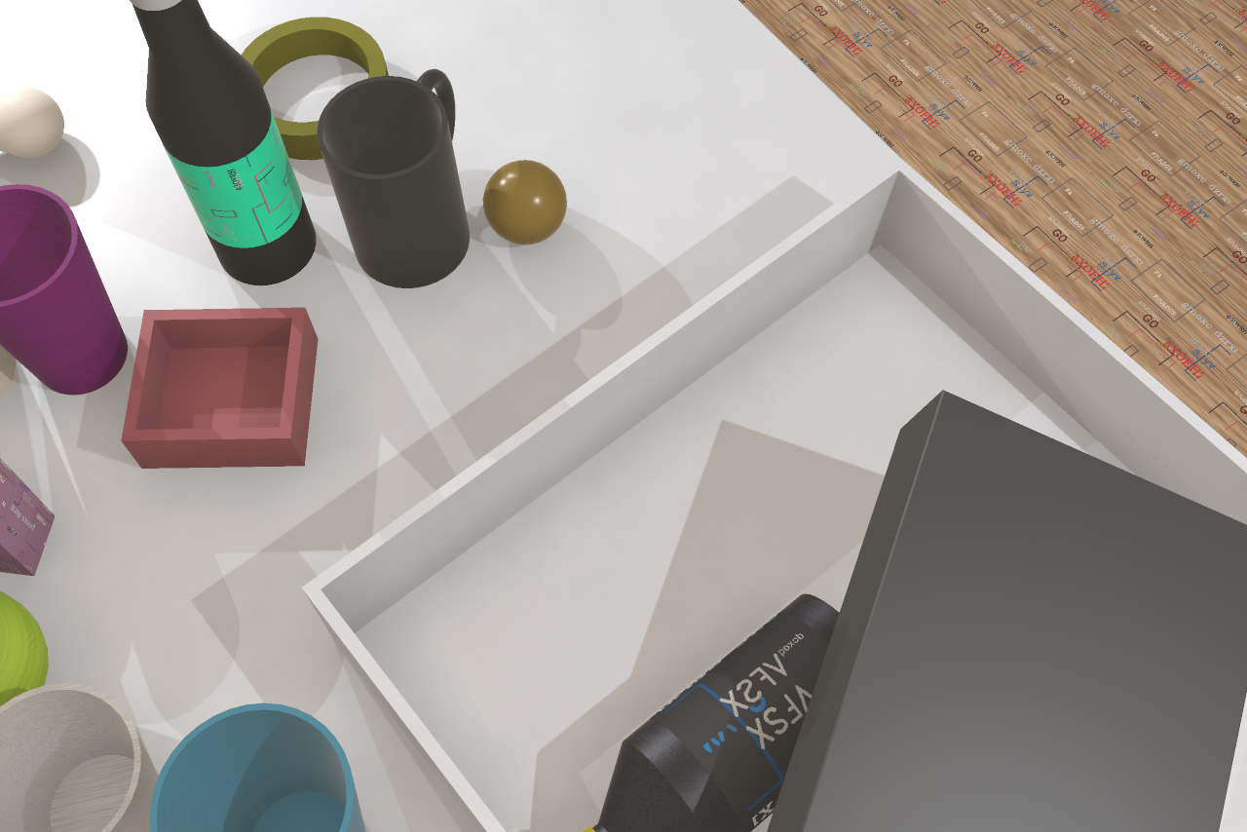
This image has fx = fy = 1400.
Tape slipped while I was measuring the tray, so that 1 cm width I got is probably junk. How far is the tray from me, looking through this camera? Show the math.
Real size ≈ 9.7 cm
Edges: (131, 388), (312, 388)
Size in the image = 312 − 131 = 181 px
Distance from the camera = focal length × real size / size in the image = 1400 × 9.7 / 181 = 75.0 cm
